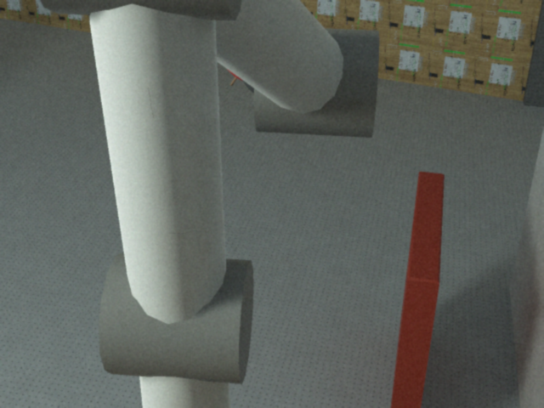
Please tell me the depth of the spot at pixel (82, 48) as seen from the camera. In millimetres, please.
4008 millimeters
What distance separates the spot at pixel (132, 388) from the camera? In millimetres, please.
1829 millimeters
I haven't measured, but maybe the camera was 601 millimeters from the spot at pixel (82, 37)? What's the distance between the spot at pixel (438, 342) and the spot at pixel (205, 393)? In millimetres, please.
1584 millimeters
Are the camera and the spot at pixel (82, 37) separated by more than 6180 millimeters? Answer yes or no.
no
